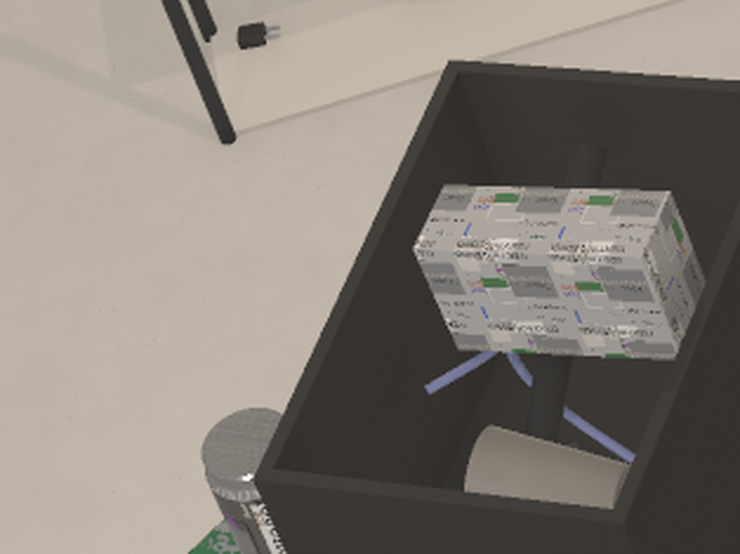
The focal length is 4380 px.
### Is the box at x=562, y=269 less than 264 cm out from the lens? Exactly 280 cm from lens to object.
no

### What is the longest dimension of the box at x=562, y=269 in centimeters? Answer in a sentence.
It's 18 cm long.

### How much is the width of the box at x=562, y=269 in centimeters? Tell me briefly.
11 cm wide.

